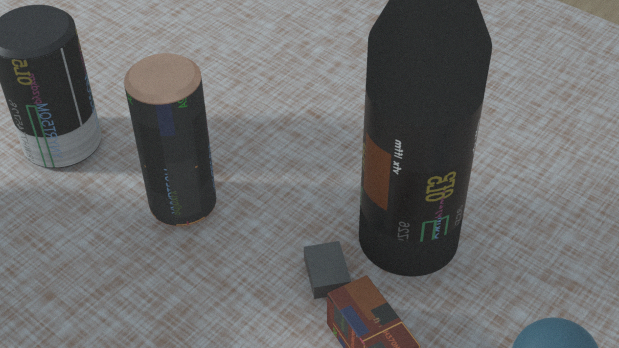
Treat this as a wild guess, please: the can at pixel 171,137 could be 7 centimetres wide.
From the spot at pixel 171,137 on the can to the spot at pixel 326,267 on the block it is 14.4 centimetres.
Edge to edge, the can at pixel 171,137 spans 5.2 centimetres.
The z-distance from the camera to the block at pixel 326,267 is 64.2 centimetres.
